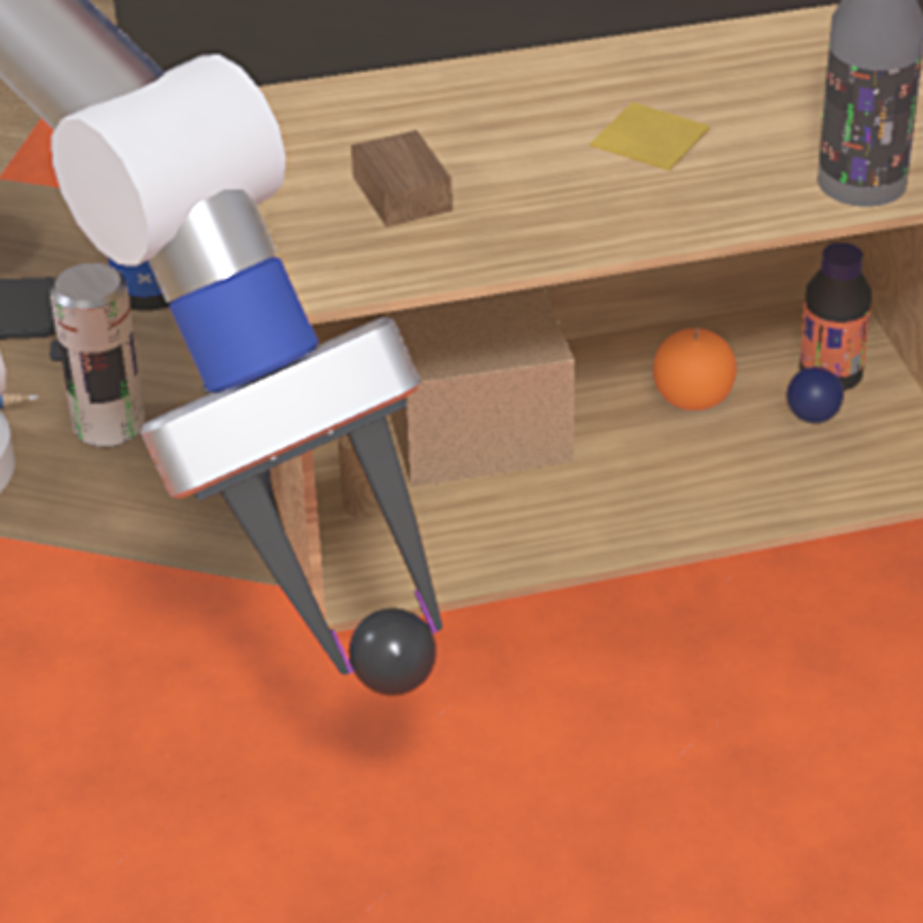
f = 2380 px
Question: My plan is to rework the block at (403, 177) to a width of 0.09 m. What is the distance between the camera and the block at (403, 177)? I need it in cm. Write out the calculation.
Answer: Actual size ≈ 5.4 cm
Edges: (360, 188), (443, 168)
Size in the image = sqrt((443 - 360)^2 + (188 - 168)^2) = 85 px
Depth = focal length * actual size / size in the image = 2380 * 5.4 / 85 = 151.2 cm
